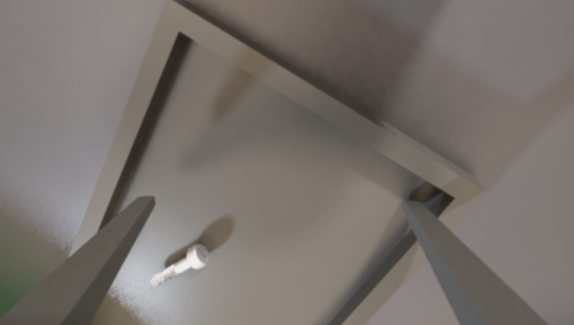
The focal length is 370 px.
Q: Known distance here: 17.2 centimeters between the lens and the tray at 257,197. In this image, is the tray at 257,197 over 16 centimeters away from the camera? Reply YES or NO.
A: YES
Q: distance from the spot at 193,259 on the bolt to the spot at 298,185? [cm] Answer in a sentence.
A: I get 6.2 centimeters.
